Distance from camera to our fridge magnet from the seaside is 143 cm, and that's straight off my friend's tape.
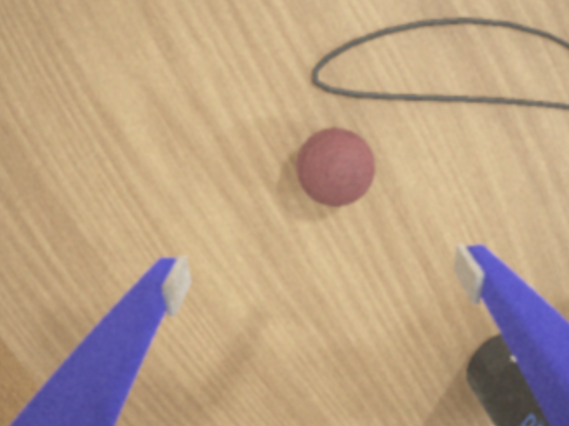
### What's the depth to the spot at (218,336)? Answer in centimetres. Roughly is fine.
27

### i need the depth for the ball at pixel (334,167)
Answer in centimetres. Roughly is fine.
21

